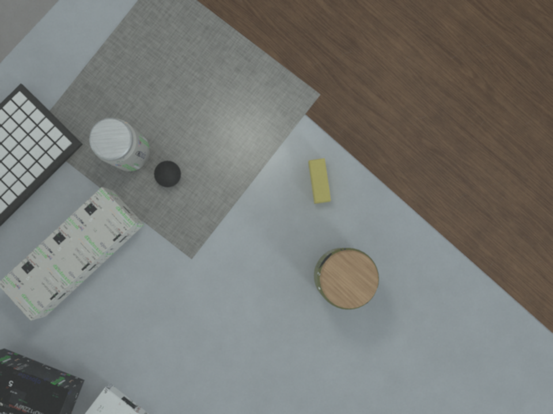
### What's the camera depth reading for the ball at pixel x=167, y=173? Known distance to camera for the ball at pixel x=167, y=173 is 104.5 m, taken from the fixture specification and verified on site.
I think there's been a mix-up: it looks like 104.5 cm, not 104.5 m.

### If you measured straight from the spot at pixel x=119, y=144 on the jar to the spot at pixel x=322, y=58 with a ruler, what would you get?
Around 106.3 cm, point to point.

